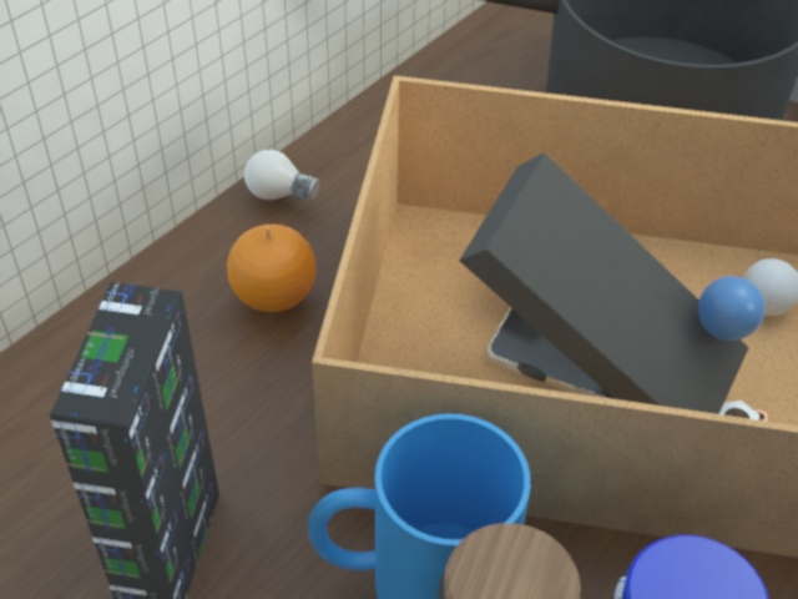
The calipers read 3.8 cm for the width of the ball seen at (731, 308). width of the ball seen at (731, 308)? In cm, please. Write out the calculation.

True size ≈ 3.8 cm (as stated)
No estimate is needed, so the answer is 3.8 cm.
